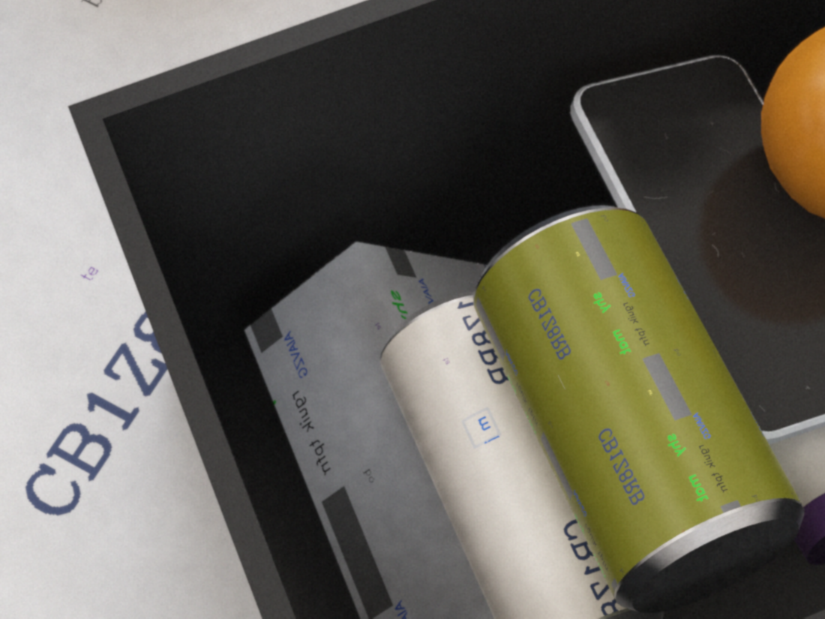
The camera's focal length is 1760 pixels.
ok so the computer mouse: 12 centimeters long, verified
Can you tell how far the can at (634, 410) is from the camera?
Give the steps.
Actual span ≈ 13.3 cm
Endpoints: (543, 221), (726, 588)
Span in pixels = √((726 - 543)² + (588 - 221)²) = 410 px
Depth = focal length · actual span / span in pixels = 1760 · 13.3 / 410 = 57.1 cm
